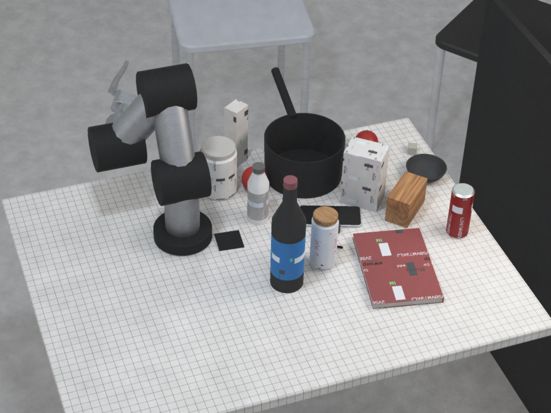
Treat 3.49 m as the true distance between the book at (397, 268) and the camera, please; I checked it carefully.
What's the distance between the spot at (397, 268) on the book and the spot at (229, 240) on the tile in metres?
approx. 0.48 m
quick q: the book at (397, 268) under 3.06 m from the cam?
no
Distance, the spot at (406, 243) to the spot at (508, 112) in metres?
approx. 0.61 m
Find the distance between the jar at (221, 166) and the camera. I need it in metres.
approx. 3.63 m
